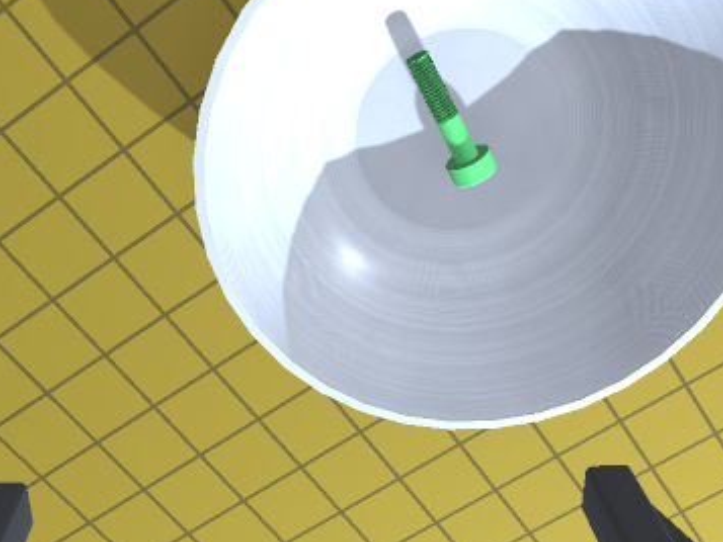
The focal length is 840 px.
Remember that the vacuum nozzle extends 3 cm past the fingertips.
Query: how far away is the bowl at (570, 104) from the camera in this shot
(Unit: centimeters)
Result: The range from the camera to the bowl at (570, 104) is 28 cm.
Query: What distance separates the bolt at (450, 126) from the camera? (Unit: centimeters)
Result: In camera coordinates, the bolt at (450, 126) has a depth of 26.8 cm.
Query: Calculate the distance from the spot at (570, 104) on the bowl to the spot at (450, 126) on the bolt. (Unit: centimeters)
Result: The spot at (570, 104) on the bowl and the spot at (450, 126) on the bolt are 4.3 cm apart.
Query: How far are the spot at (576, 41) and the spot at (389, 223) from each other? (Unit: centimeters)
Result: The straight-line distance between the spot at (576, 41) and the spot at (389, 223) is 8.5 cm.
